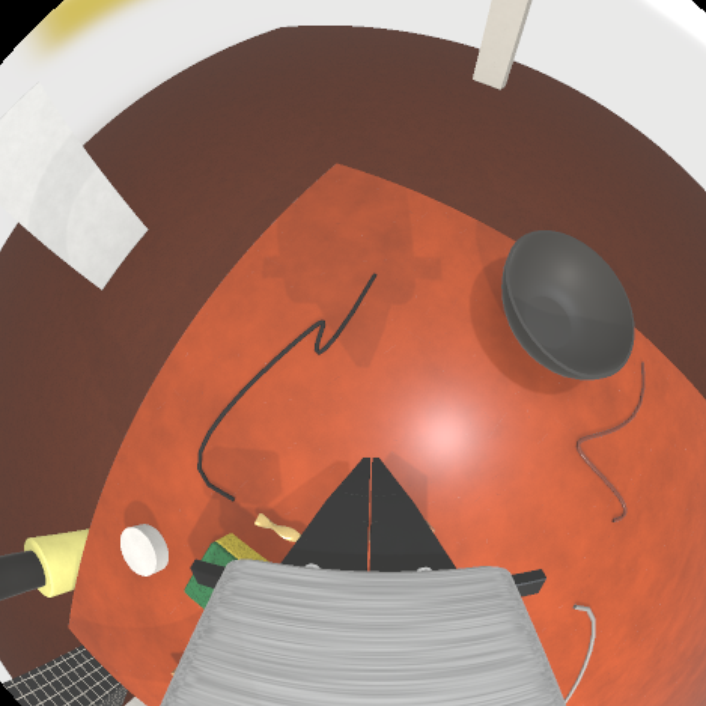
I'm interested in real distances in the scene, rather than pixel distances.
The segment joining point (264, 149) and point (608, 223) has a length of 1.934 metres.
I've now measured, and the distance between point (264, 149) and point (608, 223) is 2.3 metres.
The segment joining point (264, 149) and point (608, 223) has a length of 2.3 metres.
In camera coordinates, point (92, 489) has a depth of 1.005 metres.
